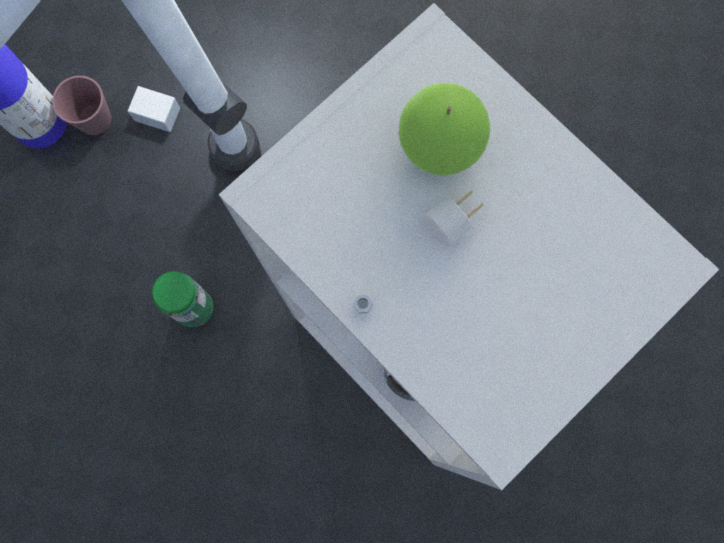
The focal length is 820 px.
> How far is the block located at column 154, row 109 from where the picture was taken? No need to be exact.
129 cm, roughly.
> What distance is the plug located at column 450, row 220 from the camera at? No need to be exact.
Around 61 cm.
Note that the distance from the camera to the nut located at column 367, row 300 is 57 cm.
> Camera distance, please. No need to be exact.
The answer is 57 cm.
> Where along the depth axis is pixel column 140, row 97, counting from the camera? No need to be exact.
The depth is 121 cm.
